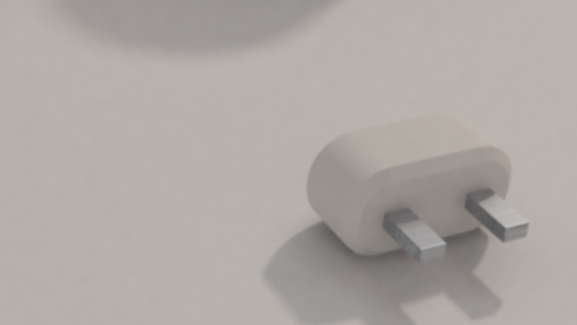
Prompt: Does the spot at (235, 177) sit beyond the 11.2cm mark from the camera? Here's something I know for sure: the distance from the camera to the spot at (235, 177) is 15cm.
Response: yes

